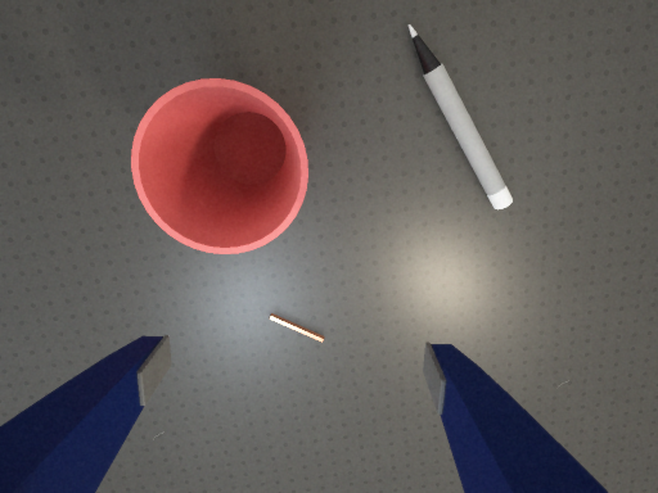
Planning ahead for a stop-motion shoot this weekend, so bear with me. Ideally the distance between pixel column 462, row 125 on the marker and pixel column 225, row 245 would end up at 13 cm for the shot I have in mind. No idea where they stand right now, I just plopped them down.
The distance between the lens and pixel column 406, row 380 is 34.6 cm.
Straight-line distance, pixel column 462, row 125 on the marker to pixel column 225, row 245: 16.8 cm.
